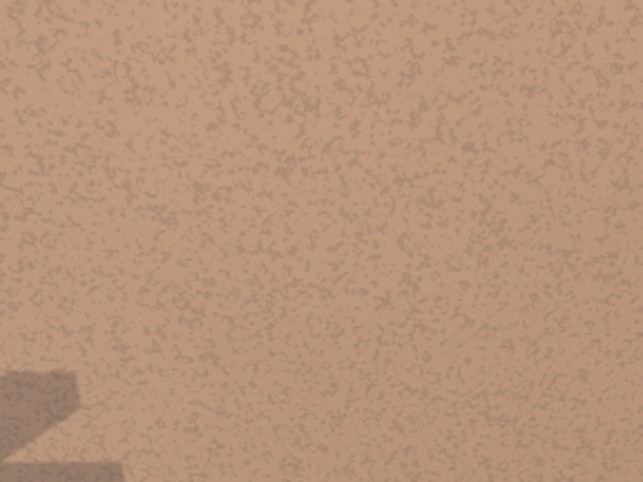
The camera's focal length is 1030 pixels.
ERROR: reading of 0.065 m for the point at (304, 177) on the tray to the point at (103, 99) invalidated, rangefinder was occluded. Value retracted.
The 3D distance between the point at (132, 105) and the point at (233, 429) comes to 0.07 m.
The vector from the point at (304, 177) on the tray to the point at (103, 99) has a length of 0.035 m.
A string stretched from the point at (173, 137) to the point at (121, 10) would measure 0.022 m.
